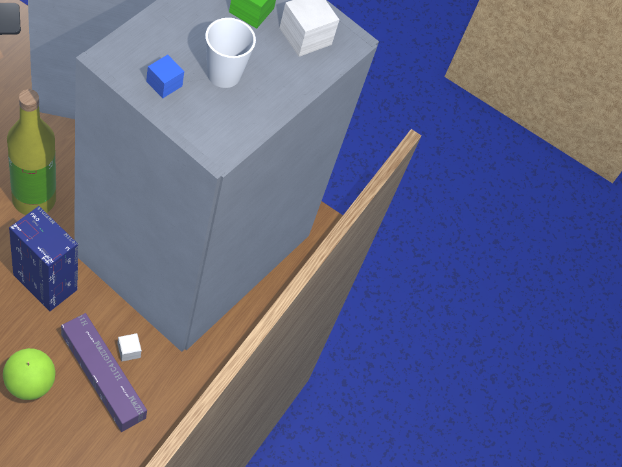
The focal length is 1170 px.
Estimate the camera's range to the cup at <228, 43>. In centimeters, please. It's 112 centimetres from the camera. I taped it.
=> 112
